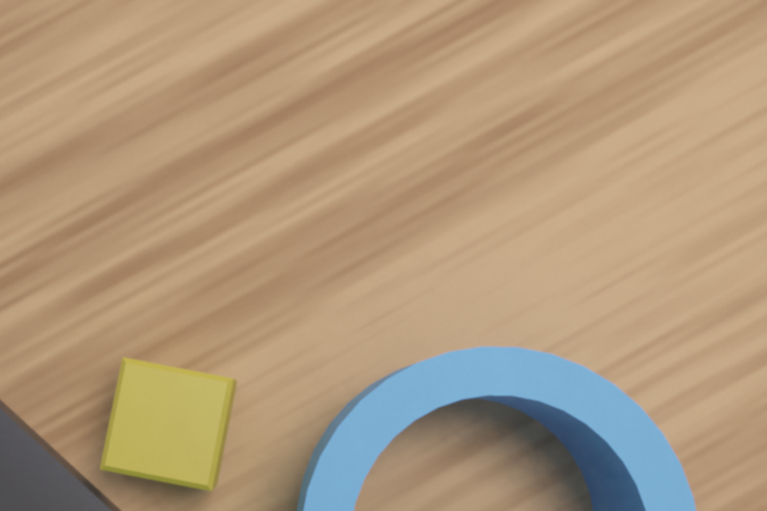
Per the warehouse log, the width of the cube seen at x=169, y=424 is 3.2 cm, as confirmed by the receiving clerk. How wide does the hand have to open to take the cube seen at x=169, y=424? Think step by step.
Actual span: about 3.2 cm (as stated)
So the width is 3.2 cm.
